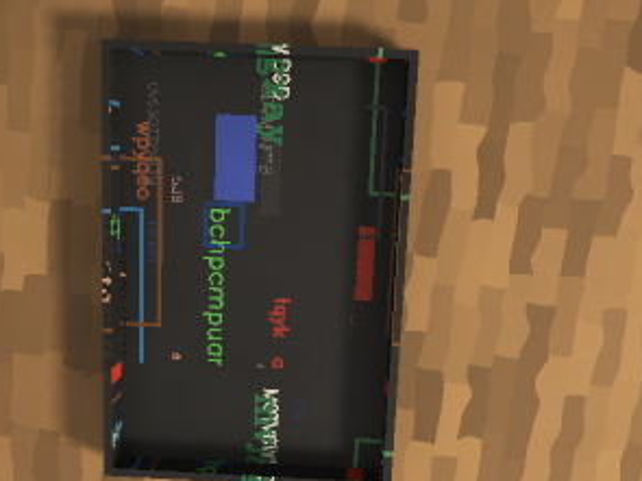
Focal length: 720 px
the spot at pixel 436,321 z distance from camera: 0.309 meters
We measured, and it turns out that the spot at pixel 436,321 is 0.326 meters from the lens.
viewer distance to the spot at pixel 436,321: 0.326 meters
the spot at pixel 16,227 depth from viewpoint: 0.323 meters
